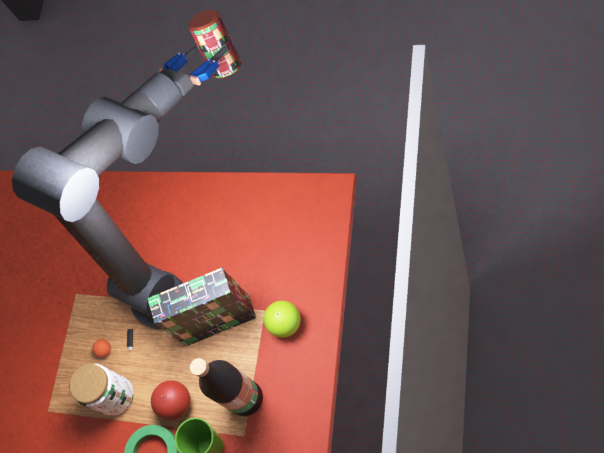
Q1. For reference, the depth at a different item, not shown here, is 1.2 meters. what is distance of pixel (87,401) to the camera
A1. 1.81 meters

